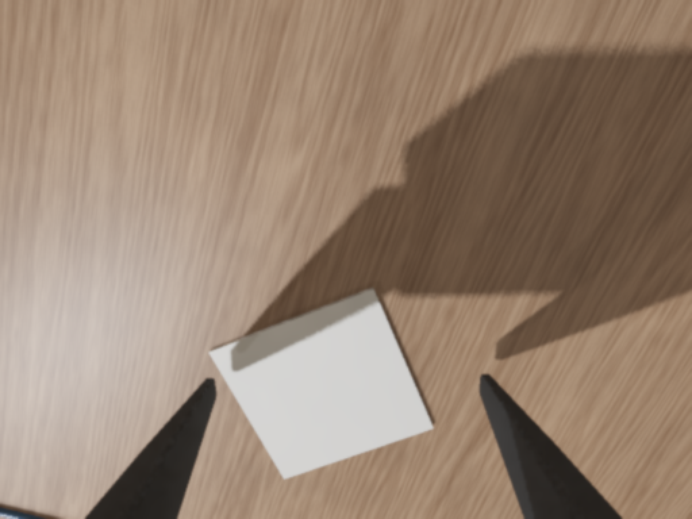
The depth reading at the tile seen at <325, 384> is 18.4 cm.
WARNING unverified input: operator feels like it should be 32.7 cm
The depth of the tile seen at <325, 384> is 18.4 cm.
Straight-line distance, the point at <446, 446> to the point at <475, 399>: 2.7 cm.
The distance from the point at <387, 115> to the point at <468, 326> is 8.6 cm.
